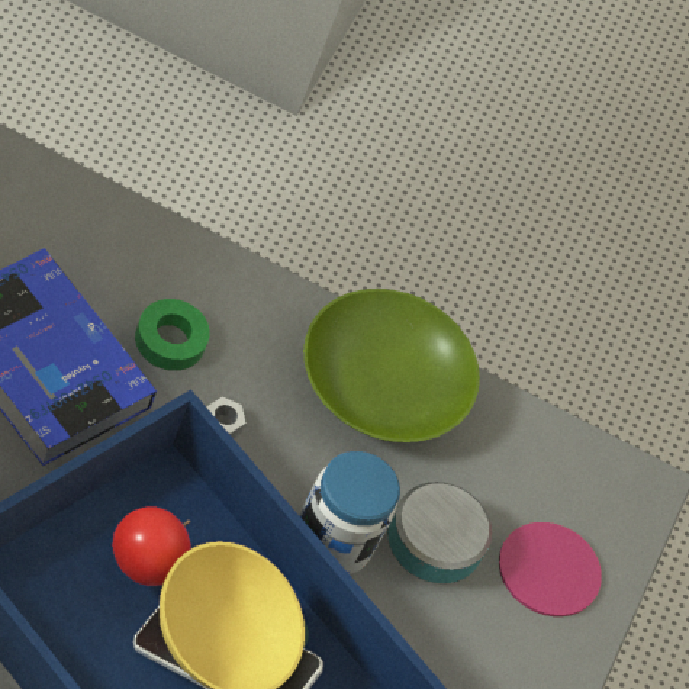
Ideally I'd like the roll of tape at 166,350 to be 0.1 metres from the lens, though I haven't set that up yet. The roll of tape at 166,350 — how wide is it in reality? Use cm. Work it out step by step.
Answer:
Depth: about 236.1 cm
Edges: (138, 323), (205, 346)
Span in pixels = sqrt((205 - 138)^2 + (346 - 323)^2) = 71 px
Focal length: about 2680 px
Real span = depth * span in pixels / focal length = 236.1 * 71 / 2680 = 6.3 cm
